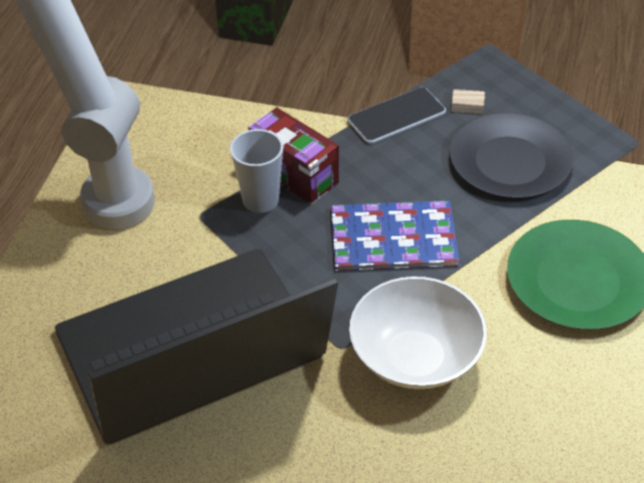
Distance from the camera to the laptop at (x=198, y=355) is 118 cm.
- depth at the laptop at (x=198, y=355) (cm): 118
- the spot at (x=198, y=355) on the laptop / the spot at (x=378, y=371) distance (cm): 20
